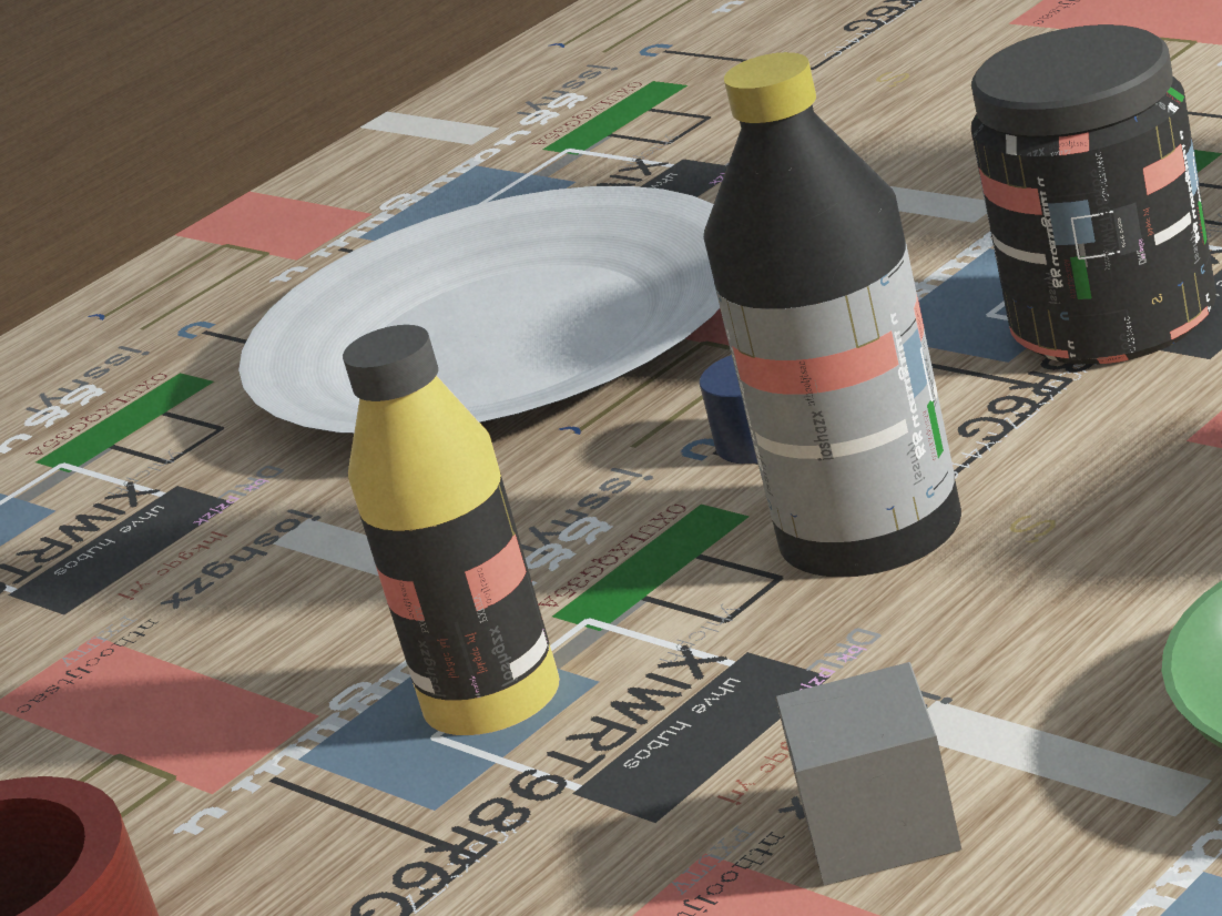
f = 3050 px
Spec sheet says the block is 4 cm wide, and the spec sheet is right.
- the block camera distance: 82.6 cm.
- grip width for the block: 4 cm.
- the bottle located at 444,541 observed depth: 91.7 cm.
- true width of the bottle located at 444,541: 4.4 cm.
